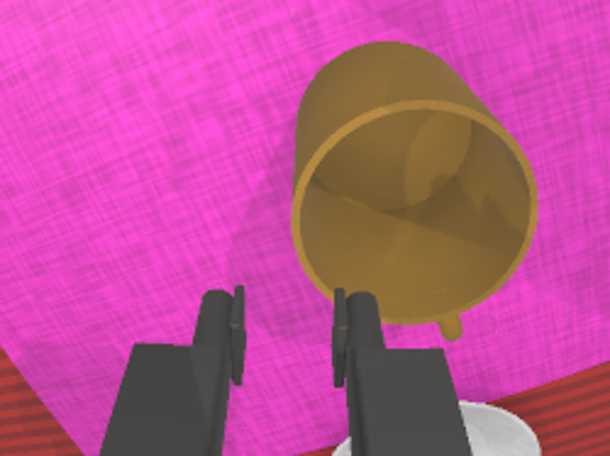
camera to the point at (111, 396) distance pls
38 cm.

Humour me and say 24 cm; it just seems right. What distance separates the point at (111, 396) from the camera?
38 cm.

